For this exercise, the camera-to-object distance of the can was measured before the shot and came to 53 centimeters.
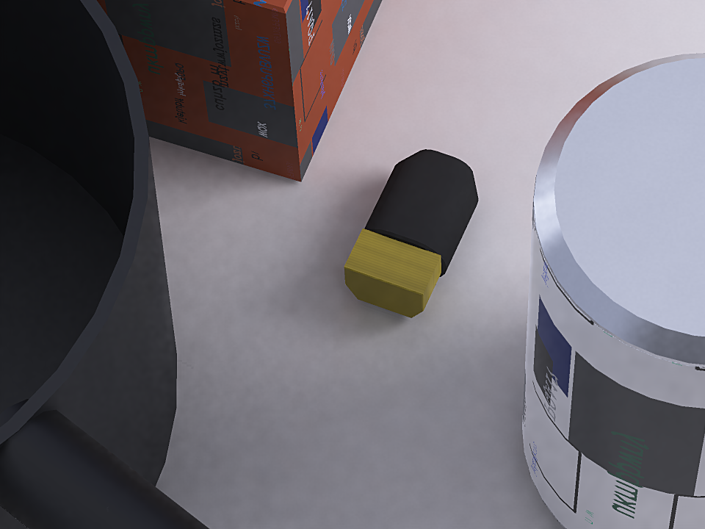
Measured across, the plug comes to 2 centimeters.
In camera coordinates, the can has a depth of 53 centimeters.
